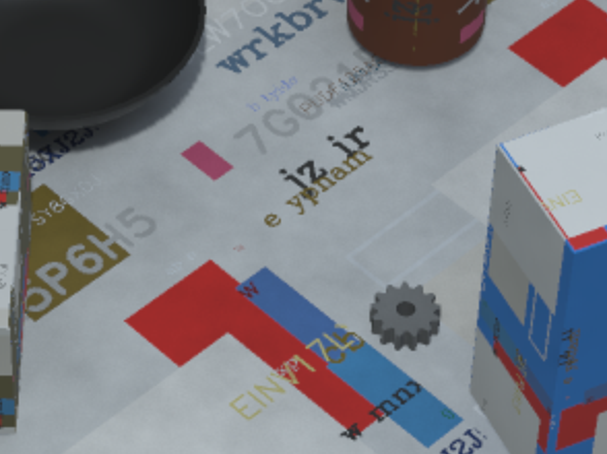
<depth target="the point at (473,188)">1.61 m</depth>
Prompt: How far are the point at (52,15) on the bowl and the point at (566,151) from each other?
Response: around 0.38 m

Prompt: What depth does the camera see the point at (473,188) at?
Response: 1.61 m

